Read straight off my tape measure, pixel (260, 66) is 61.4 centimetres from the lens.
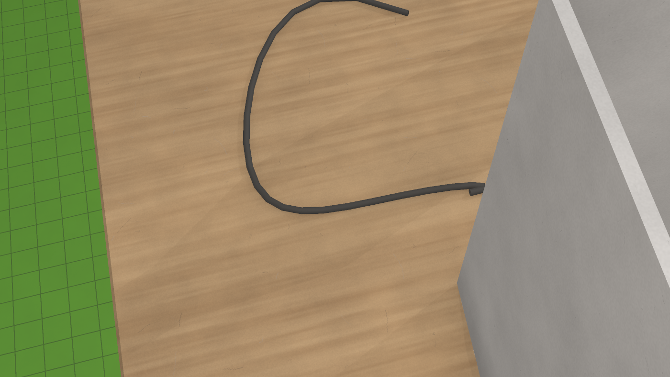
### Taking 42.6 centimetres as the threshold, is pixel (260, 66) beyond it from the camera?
yes

